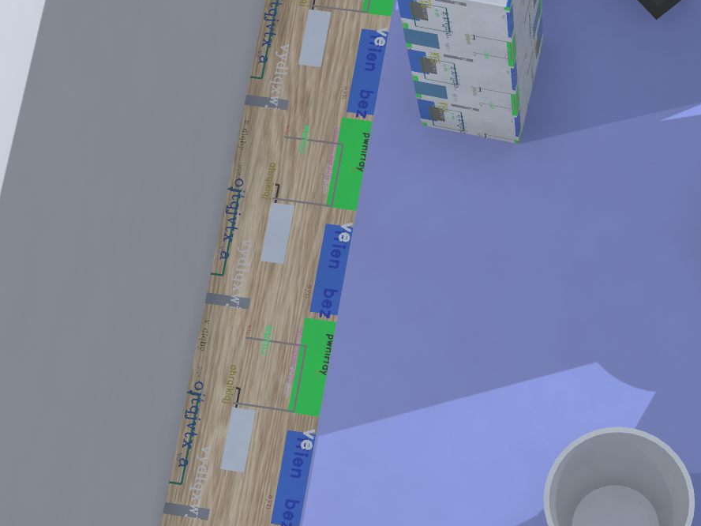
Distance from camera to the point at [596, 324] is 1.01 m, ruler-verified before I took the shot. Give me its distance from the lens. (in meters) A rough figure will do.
1.01
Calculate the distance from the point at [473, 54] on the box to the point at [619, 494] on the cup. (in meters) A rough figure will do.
0.23
